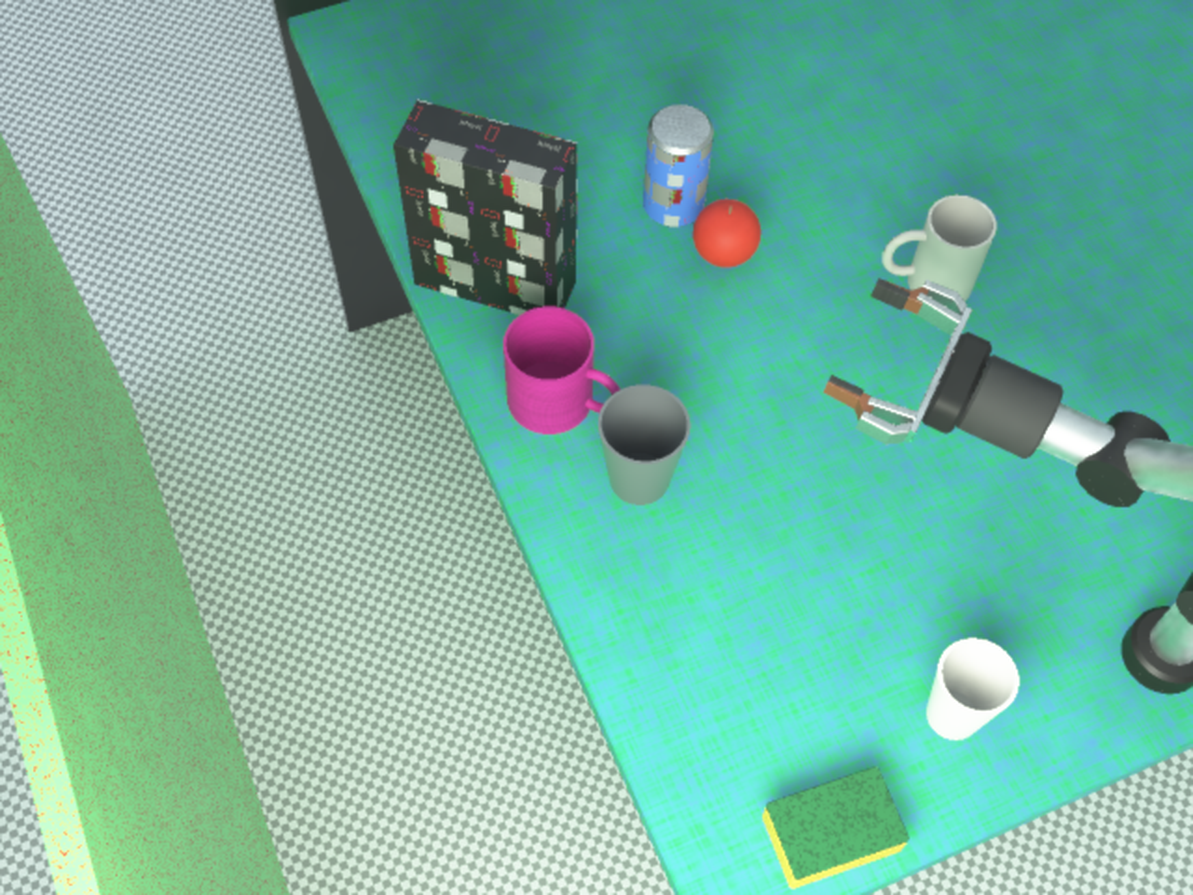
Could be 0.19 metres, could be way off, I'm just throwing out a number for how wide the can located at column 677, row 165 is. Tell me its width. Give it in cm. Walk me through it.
Depth: about 148.6 cm
Endpoints: (645, 163), (706, 168)
Apparent size = sqrt((706 - 645)^2 + (168 - 163)^2) = 61 px
Focal length: about 1470 px
True size = depth * apparent size / focal length = 148.6 * 61 / 1470 = 6.2 cm
